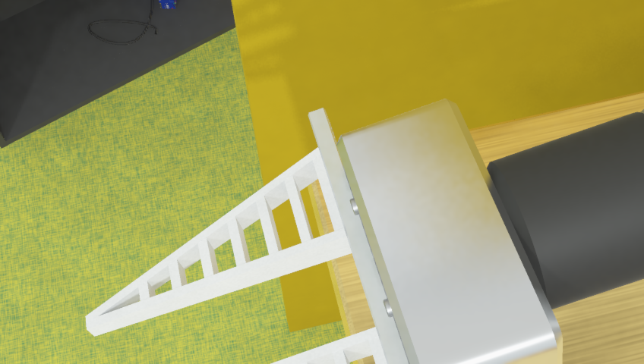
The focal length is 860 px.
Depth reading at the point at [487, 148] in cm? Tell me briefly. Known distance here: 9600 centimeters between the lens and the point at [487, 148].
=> Roughly 38.4 centimeters. The 9600 centimeters figure must have the wrong number or unit.
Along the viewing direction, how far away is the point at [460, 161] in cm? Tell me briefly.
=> Depth: 24 centimeters.
